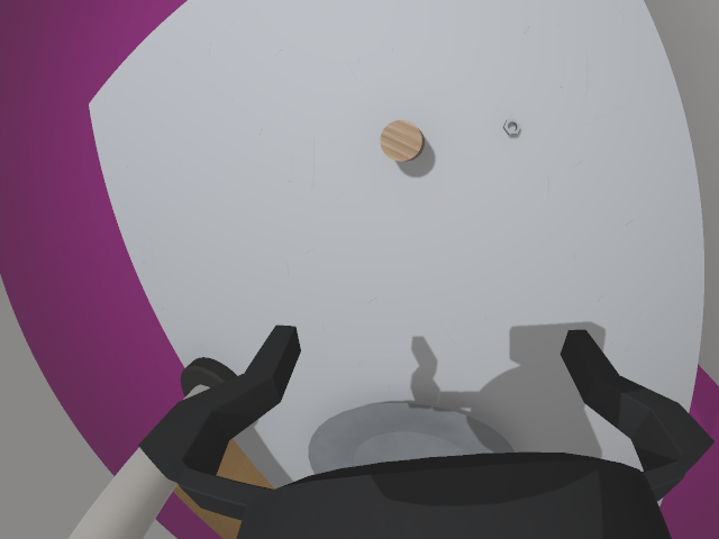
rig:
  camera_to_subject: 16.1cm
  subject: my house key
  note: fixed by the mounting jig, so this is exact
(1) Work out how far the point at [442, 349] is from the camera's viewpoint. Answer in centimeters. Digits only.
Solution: 24.7
